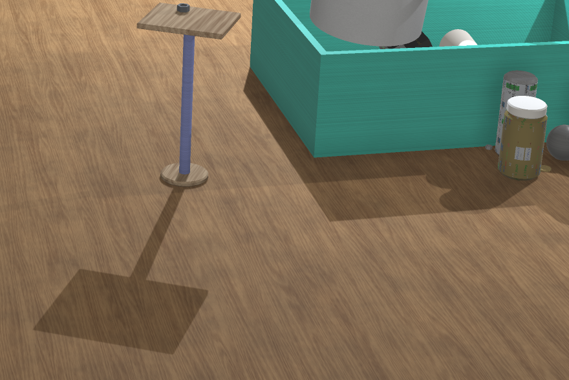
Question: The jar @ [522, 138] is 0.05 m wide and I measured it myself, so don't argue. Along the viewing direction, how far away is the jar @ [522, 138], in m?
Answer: 1.66 m.

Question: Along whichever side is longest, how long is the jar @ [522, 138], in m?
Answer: 0.1 m.

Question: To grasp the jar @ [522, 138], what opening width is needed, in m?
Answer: 0.05 m.

